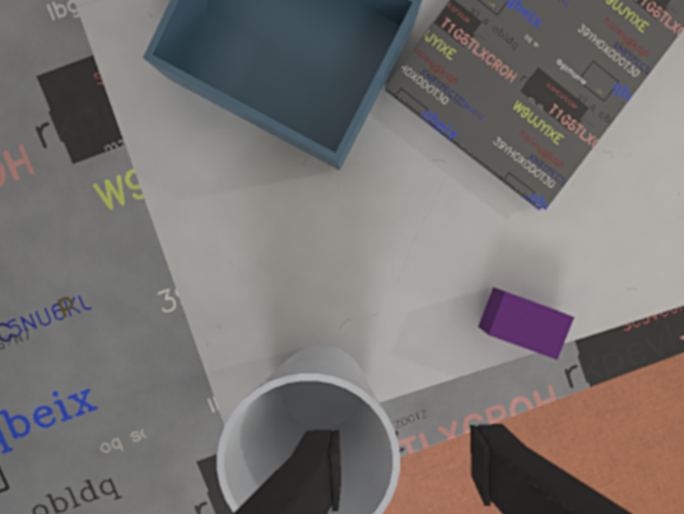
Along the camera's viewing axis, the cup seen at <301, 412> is 0.326 metres out.
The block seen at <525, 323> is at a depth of 0.299 metres.
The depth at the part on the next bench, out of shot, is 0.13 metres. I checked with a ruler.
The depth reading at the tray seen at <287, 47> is 0.314 metres.
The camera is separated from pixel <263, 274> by 0.325 metres.
